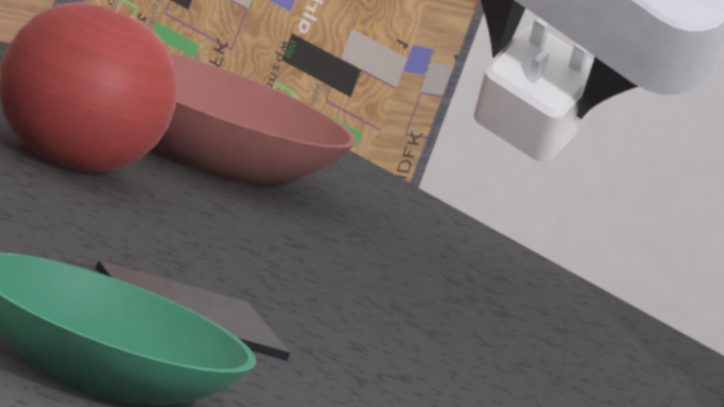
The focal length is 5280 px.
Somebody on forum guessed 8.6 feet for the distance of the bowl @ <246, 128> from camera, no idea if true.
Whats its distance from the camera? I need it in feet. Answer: 7.7
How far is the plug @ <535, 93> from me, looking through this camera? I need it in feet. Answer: 7.8
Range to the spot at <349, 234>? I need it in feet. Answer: 7.8
